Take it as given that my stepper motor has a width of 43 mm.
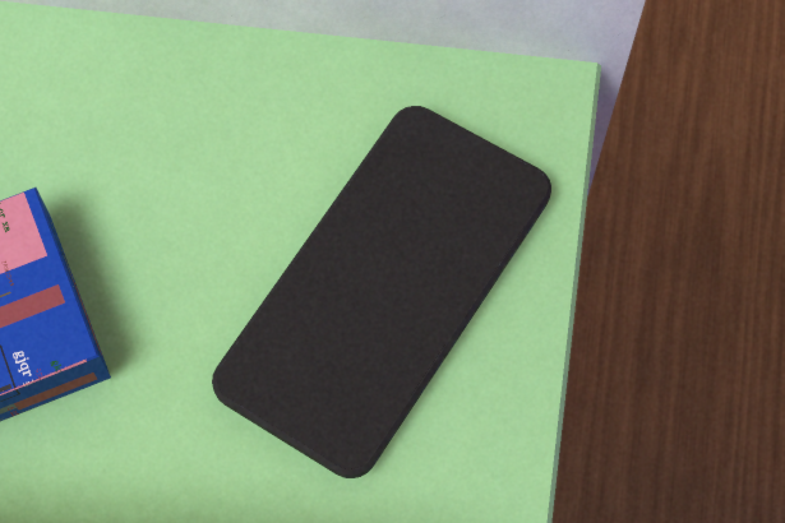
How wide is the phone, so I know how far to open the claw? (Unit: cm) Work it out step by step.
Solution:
Distance ≈ 57.4 cm
Edges: (308, 238), (458, 337)
Size in the image = sqrt((458 - 308)^2 + (337 - 238)^2) = 180 px
Focal length ≈ 1440 px
True size = distance * size in the image / focal length = 57.4 * 180 / 1440 = 7.2 cm
